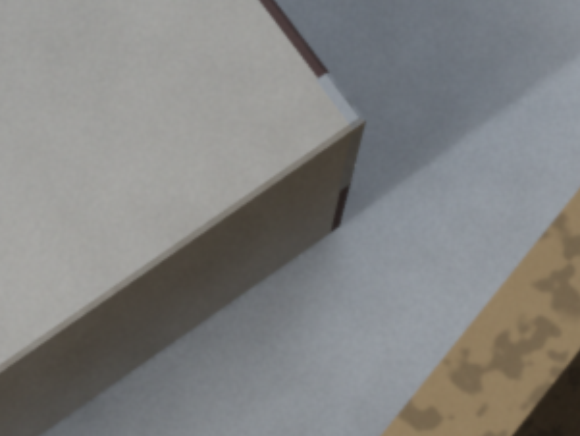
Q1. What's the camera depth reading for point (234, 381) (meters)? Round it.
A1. The depth is 0.35m.

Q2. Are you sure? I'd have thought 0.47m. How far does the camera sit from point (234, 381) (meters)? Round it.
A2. That's 0.35m.

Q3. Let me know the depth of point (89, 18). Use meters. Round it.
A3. Around 0.3m.

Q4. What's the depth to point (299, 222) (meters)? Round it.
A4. I'd say 0.33m.

